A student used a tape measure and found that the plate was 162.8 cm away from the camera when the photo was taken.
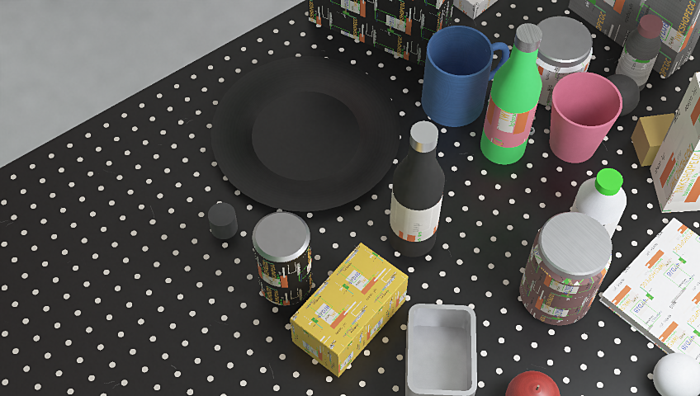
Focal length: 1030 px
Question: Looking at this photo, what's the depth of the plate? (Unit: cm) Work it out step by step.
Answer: Distance ≈ 162.8 cm (your figure)
So the depth is 162.8 cm.
